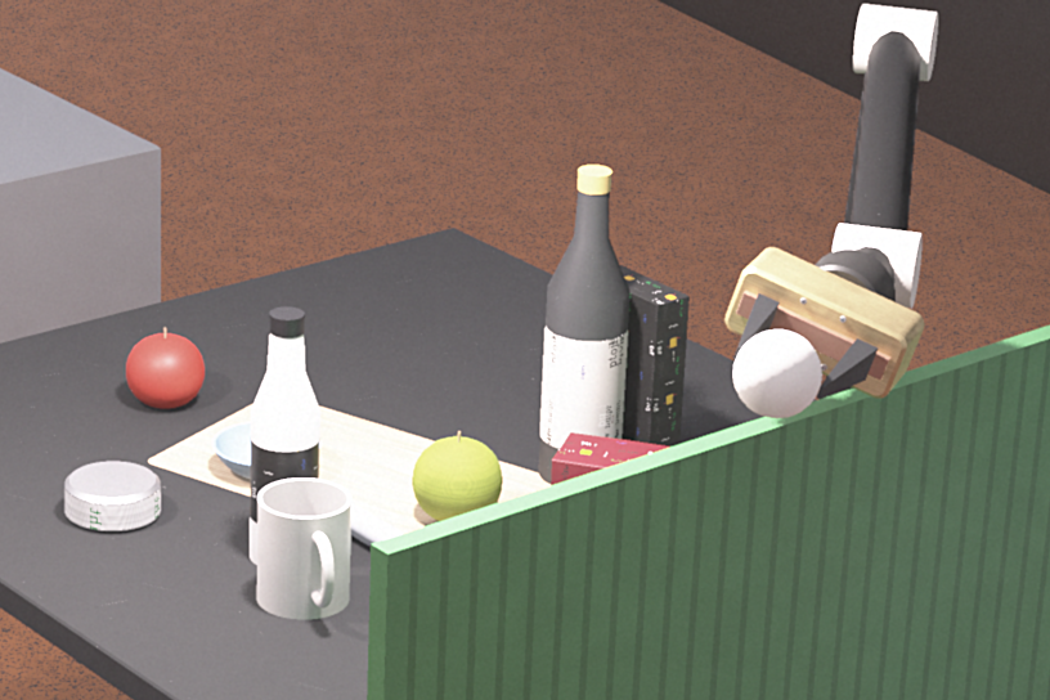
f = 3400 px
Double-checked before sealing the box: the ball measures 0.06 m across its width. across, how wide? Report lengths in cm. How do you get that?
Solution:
True size = 6.0 cm, as given
There's nothing to calculate: the width is 6.0 cm.
